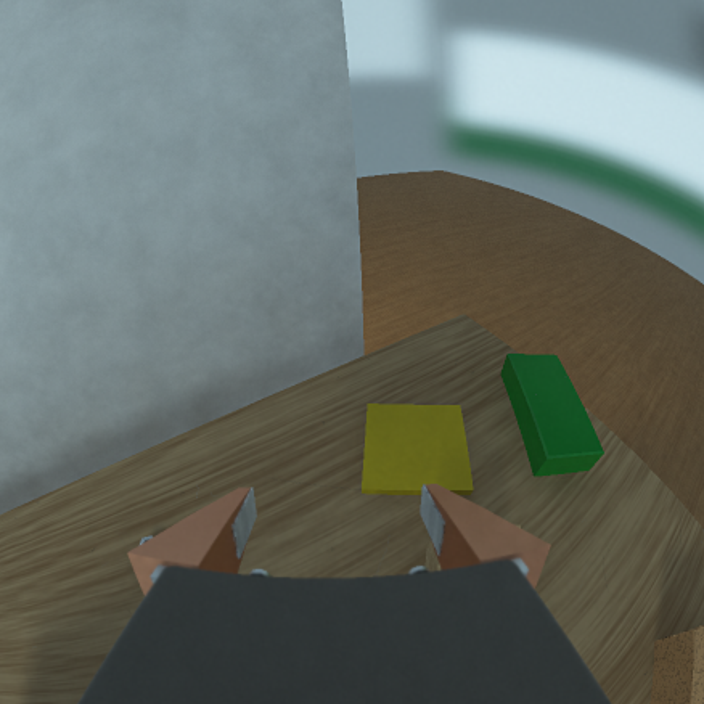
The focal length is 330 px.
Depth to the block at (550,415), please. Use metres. About 0.198 m.
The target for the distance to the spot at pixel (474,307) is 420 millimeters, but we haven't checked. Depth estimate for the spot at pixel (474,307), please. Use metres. About 1.593 m.
